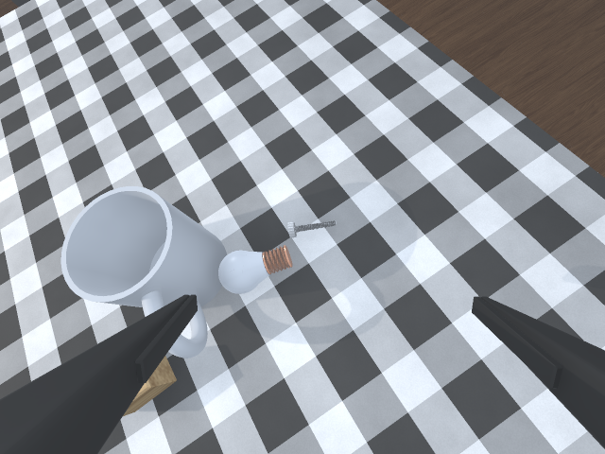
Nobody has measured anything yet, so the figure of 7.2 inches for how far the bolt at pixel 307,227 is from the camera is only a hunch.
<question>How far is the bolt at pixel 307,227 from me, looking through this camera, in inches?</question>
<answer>8.6 inches</answer>
